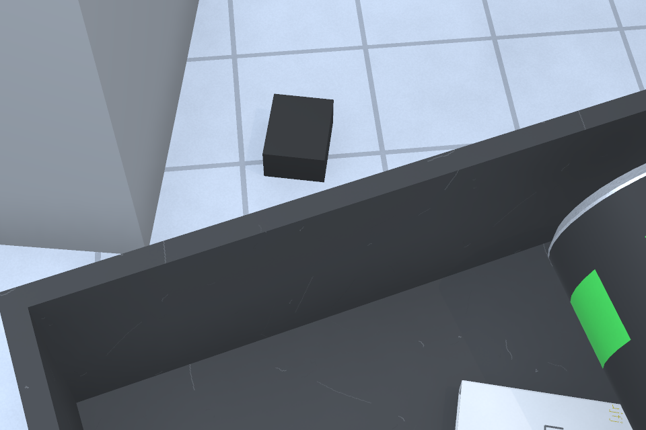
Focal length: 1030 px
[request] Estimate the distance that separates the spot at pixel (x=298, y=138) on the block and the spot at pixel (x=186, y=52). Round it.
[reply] Around 0.07 meters.
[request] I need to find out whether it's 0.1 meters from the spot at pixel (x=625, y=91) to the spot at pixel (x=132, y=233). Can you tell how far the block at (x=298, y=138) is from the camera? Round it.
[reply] Around 0.4 meters.
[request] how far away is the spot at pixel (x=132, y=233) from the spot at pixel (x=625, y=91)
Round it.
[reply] Around 0.22 meters.
